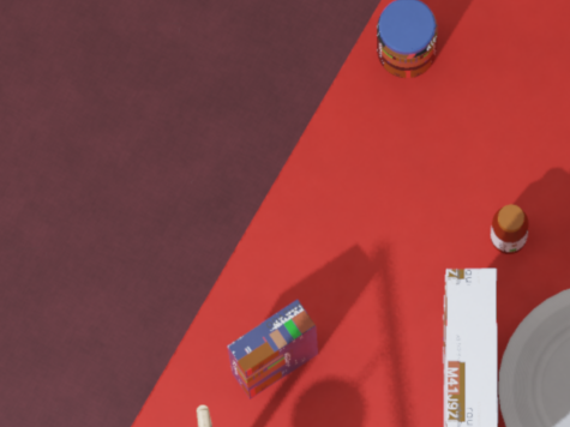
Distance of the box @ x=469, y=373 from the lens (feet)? approx. 16.4 feet
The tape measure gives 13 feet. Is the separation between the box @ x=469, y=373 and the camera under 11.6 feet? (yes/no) no
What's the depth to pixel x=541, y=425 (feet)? approx. 13.7 feet
